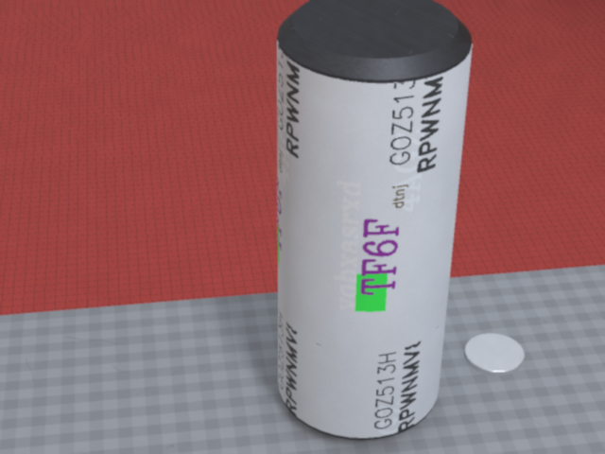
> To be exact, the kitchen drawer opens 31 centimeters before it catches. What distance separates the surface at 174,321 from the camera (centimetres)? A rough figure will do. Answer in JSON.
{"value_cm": 43}
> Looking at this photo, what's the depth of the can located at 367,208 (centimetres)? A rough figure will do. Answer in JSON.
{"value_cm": 33}
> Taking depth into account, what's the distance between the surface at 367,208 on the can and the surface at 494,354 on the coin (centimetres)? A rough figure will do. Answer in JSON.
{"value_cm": 11}
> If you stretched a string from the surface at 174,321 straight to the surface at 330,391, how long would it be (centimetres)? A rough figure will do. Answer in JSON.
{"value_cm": 9}
